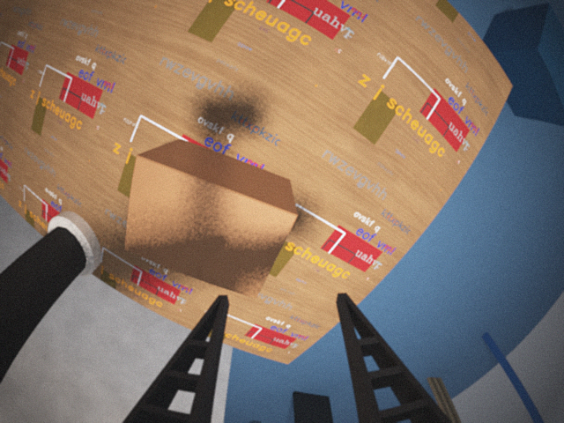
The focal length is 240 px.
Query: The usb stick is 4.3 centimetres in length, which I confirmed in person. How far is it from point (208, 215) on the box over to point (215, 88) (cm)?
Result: about 11.5 centimetres
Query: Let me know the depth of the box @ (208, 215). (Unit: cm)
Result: about 14.3 centimetres
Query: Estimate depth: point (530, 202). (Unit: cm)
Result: about 98.9 centimetres
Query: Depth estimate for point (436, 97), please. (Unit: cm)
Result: about 18.5 centimetres
